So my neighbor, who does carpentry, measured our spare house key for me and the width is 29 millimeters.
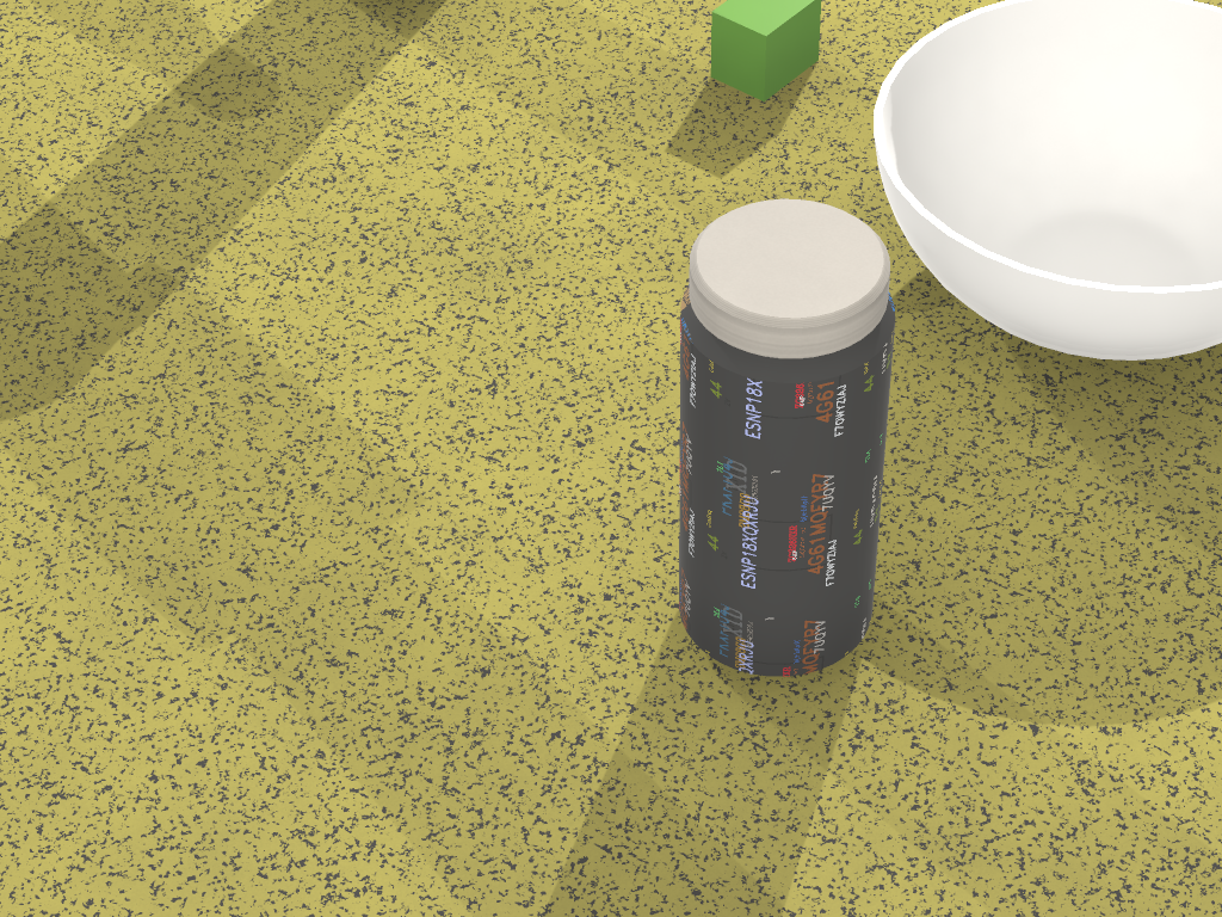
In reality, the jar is 59 millimeters wide.
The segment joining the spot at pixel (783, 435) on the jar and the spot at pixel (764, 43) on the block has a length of 318 millimeters.
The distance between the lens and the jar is 756 millimeters.
